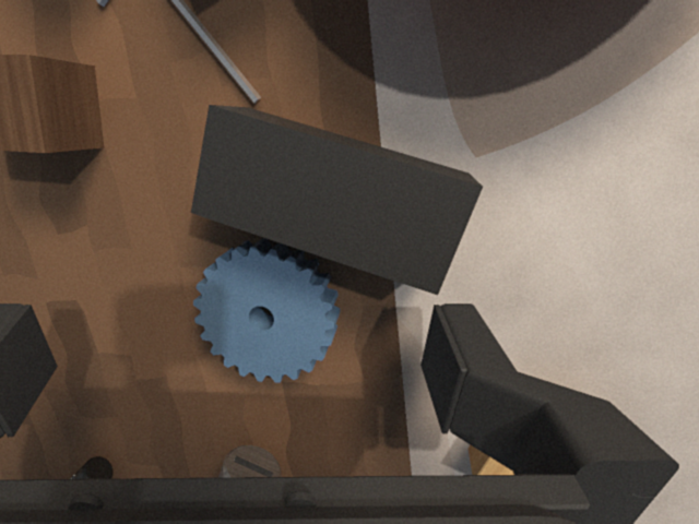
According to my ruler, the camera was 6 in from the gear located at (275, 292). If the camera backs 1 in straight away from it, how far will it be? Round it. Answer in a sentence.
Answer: Going by the figure you gave, it's 7 in.
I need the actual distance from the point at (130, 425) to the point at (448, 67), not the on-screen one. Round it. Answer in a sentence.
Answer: The segment joining the point at (130, 425) and the point at (448, 67) has a length of 8 in.
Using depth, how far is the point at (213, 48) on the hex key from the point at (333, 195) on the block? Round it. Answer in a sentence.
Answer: Between the point at (213, 48) on the hex key and the point at (333, 195) on the block, the distance is 3 in.
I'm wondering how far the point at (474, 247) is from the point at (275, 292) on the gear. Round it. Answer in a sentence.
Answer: Measured point to point, the point at (275, 292) on the gear and the point at (474, 247) are 3 in apart.
